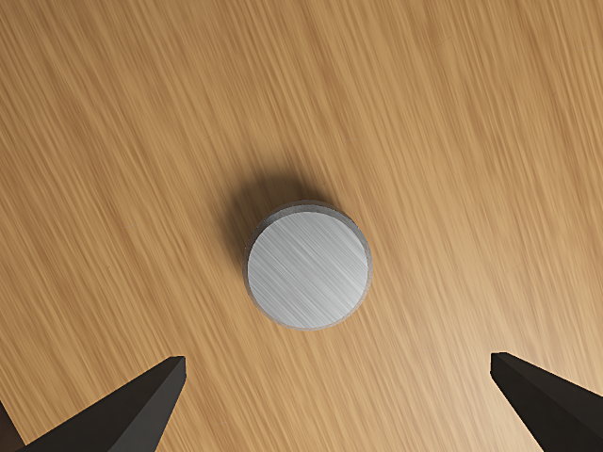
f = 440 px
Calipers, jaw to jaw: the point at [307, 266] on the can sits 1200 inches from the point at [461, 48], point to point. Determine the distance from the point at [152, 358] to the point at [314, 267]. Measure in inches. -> Looks like 5.8 inches.
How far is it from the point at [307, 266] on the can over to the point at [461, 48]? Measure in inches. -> 1200 inches can't be right. It looks like about 6.9 inches.
